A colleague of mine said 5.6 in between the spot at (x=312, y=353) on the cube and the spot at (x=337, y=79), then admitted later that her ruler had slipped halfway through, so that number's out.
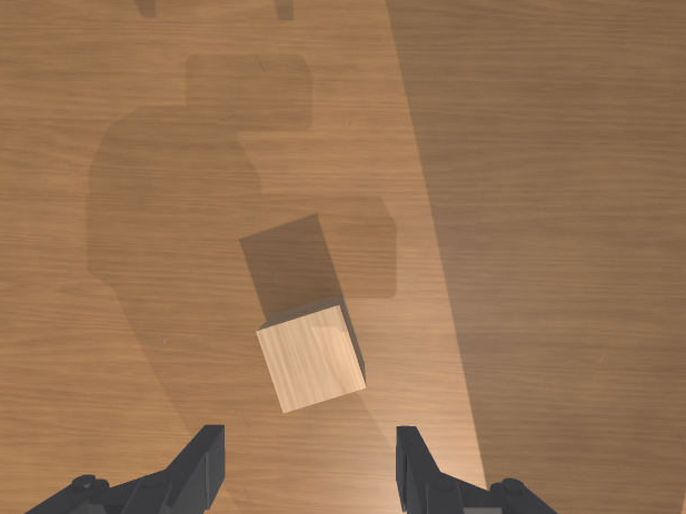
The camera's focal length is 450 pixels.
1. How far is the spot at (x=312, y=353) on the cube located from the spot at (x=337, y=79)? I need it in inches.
The distance is about 6.6 in.
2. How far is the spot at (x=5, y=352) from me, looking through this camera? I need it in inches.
That's 11.5 in.
